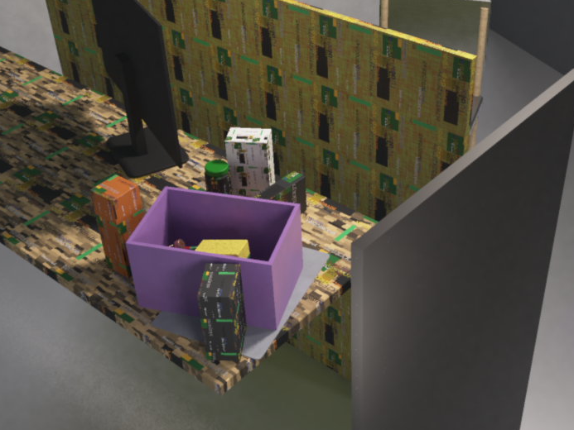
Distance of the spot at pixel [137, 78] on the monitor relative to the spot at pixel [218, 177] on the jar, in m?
0.34 m

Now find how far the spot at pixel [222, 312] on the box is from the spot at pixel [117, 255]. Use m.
0.38 m

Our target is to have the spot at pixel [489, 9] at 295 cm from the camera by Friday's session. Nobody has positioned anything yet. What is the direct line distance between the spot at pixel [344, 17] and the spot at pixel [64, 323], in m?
1.64 m

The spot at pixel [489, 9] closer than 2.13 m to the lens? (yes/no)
no

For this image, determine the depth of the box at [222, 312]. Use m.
1.54 m

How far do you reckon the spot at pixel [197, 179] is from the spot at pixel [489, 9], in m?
1.52 m

